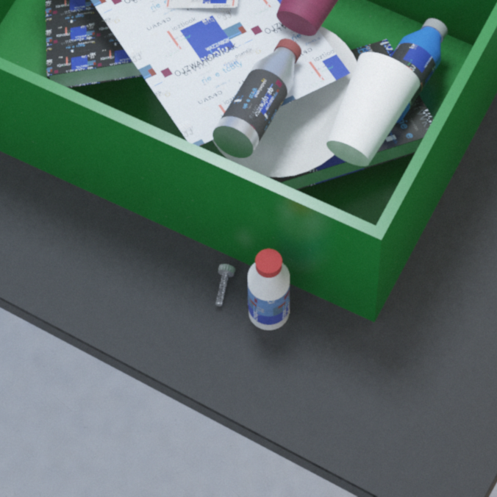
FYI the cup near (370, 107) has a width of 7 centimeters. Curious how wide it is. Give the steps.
Physical span ≈ 7.0 cm, as given
So the width is 7.0 cm.
